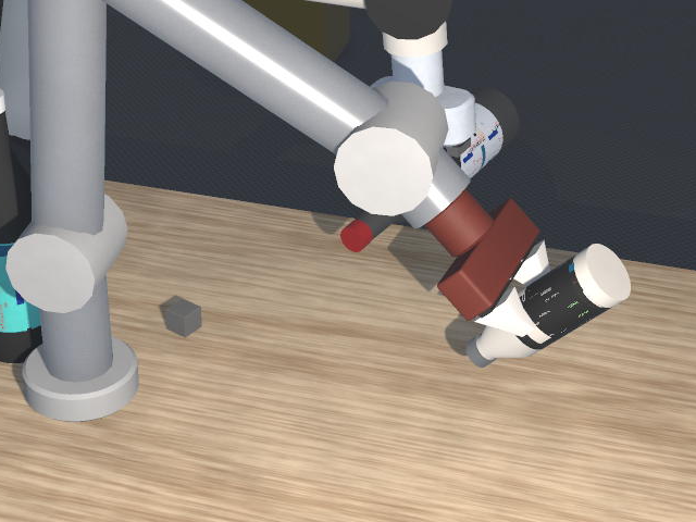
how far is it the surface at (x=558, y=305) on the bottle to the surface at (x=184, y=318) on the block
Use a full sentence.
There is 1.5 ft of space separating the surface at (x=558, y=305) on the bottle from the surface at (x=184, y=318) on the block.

The Euclidean distance from the surface at (x=558, y=305) on the bottle to the surface at (x=184, y=318) on the block measures 1.5 ft.

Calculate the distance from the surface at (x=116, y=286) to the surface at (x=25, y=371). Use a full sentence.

The distance from the surface at (x=116, y=286) to the surface at (x=25, y=371) is 0.7 ft.

